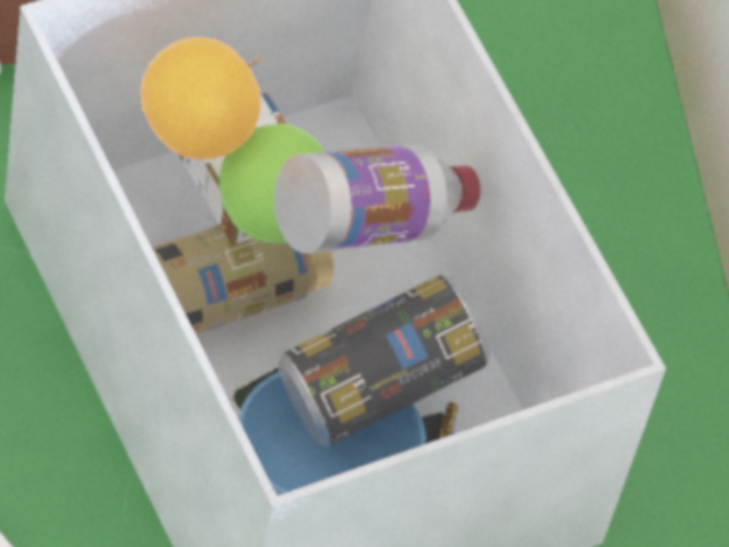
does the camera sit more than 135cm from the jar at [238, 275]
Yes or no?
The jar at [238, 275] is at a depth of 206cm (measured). yes
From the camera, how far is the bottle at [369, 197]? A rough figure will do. about 196cm
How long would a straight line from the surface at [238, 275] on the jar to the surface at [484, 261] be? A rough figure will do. about 13cm
